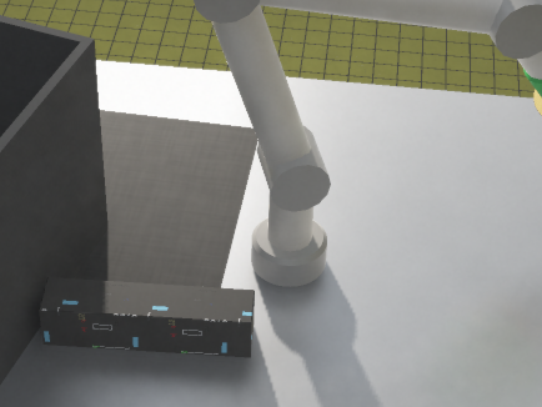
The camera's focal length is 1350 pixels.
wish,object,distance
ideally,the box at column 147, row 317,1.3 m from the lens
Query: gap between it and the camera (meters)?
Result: 1.144
